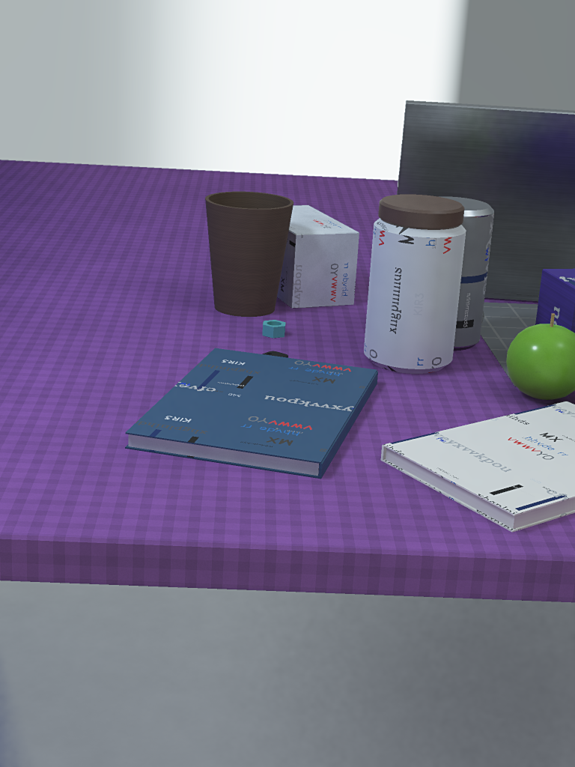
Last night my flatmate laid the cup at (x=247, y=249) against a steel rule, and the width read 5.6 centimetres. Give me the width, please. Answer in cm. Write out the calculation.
Real span ≈ 5.6 cm (given)
No estimate is needed, so the answer is 5.6 cm.
